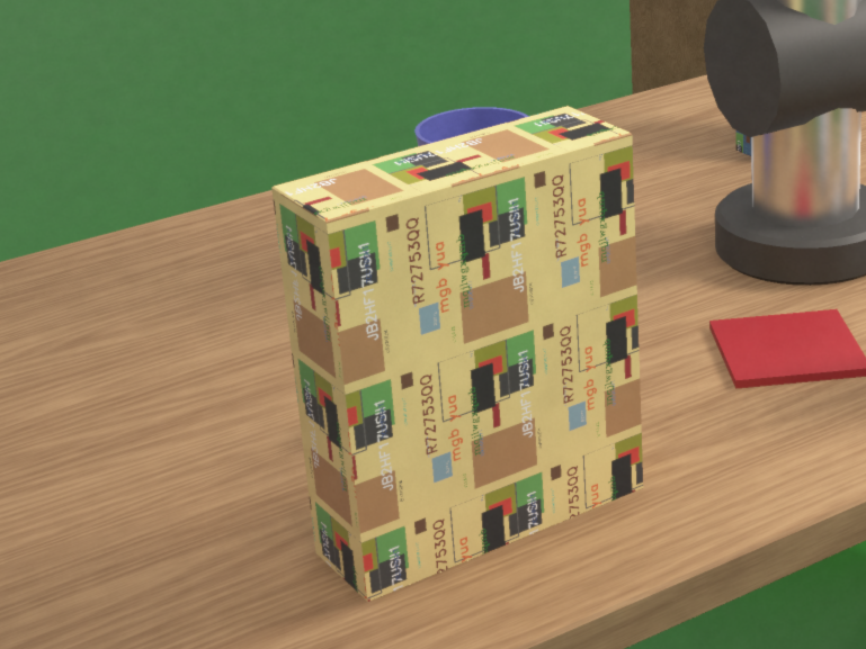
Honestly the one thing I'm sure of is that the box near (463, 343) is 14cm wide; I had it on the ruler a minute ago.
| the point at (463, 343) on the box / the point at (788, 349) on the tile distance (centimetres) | 23.4 |
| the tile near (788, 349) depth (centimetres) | 85 |
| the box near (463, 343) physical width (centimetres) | 14 |
